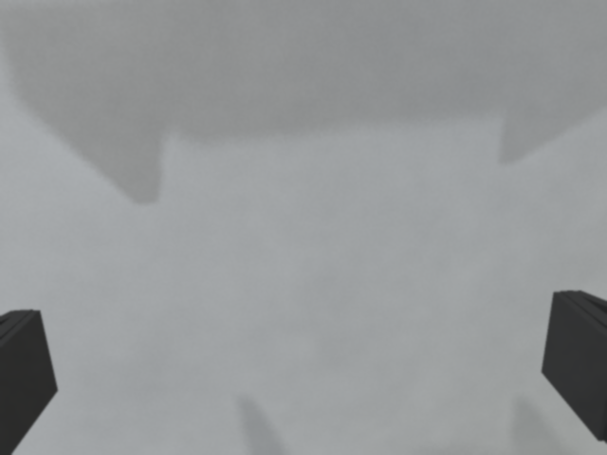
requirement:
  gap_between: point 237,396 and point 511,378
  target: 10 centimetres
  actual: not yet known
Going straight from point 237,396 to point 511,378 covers 11.2 centimetres.
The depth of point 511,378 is 19.5 centimetres.
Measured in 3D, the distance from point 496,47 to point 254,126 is 7 centimetres.
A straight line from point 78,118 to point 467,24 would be 10.4 centimetres long.
